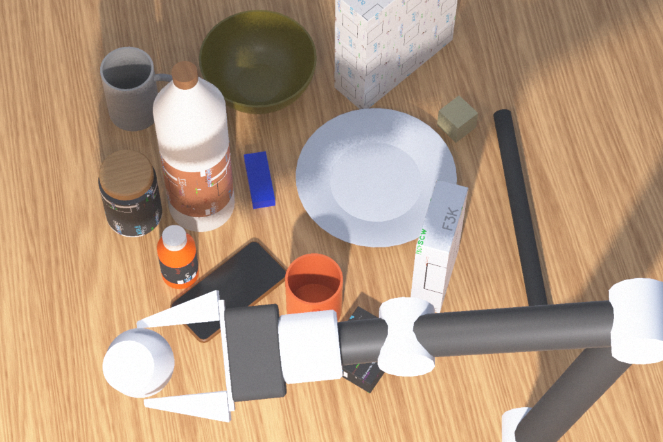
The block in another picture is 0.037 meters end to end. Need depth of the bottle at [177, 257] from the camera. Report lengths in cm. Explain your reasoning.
True size ≈ 4.8 cm
Endpoints: (158, 260), (196, 253)
Size in pixels = √((196 − 158)² + (260 − 253)²) = 39 px
Focal length ≈ 1620 px
Depth = focal length × true size ÷ size in pixels = 1620 × 4.8 ÷ 39 = 199.4 cm
